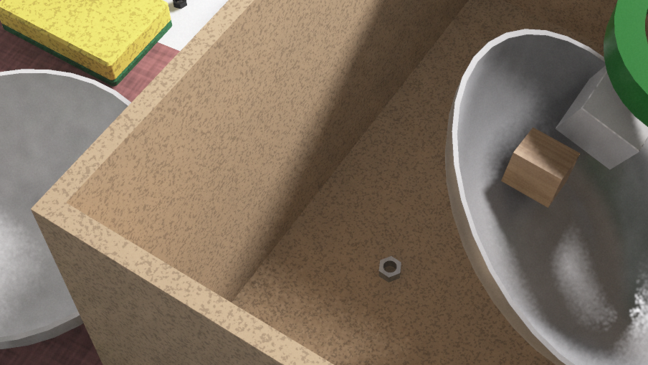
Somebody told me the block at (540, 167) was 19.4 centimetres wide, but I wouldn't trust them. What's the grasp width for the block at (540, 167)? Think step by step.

Distance from the camera ≈ 54.2 cm
Opposite edges: (514, 152), (566, 181)
Apparent size = √((566 − 514)² + (181 − 152)²) = 60 px
Focal length ≈ 1100 px
Physical size = distance from the camera × apparent size ÷ focal length = 54.2 × 60 ÷ 1100 = 3.0 cm
